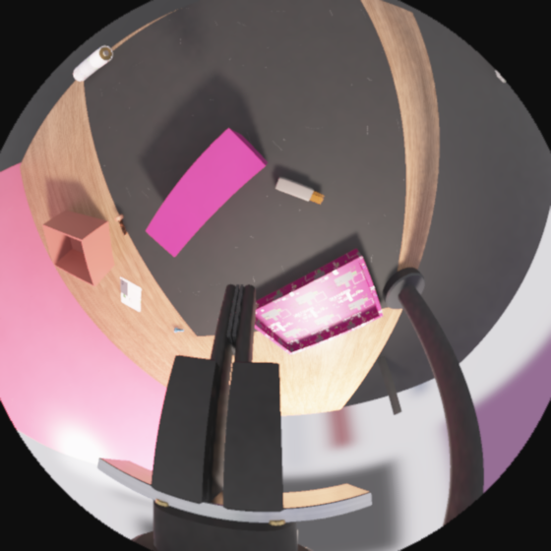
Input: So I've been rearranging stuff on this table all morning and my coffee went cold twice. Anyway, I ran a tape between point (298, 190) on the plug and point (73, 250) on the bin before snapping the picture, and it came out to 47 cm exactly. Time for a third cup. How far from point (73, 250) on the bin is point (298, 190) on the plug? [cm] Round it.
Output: 47 cm
